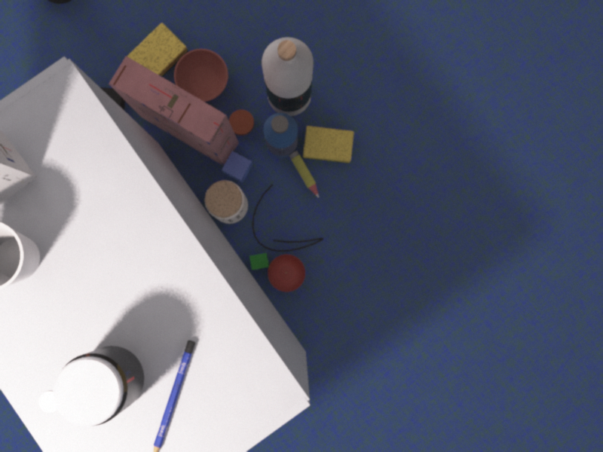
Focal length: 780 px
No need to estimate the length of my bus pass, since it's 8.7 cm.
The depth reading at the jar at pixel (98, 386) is 82 cm.
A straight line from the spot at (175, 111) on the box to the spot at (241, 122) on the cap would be 27.3 cm long.
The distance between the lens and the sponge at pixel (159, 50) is 154.5 cm.
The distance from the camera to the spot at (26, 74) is 157.1 cm.
